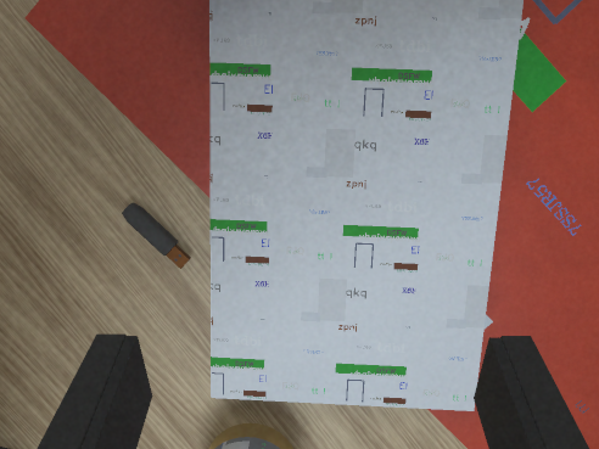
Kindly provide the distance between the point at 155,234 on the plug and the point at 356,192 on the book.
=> roughly 0.118 m
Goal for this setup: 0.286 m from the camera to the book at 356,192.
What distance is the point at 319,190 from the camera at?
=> Its depth is about 0.298 m.
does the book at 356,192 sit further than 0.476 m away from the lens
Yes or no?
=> No
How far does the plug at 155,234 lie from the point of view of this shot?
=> Around 0.31 m.
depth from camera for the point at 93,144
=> Maybe 0.312 m.
